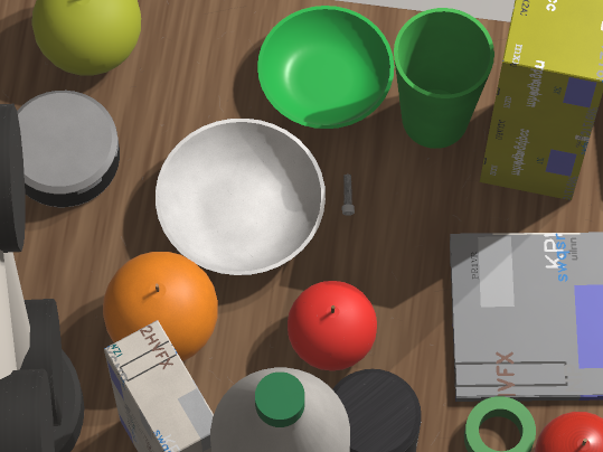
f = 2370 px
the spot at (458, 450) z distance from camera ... 5.7 ft
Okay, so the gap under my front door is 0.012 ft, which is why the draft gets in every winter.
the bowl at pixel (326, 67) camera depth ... 6 ft
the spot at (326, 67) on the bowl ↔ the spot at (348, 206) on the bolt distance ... 0.4 ft
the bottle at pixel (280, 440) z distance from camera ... 4.7 ft
